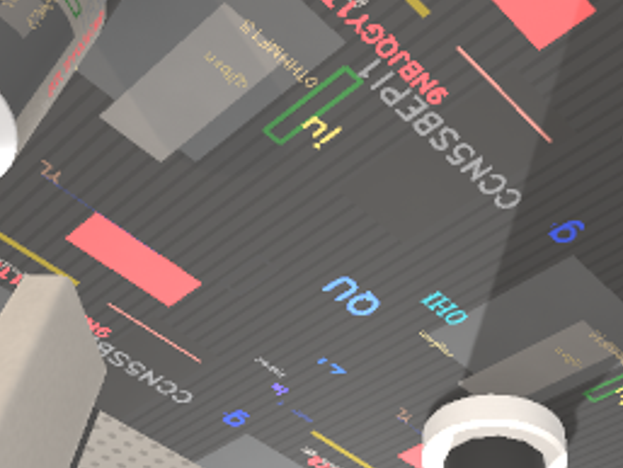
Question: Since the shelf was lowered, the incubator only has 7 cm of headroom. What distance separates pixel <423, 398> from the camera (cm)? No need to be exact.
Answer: 52

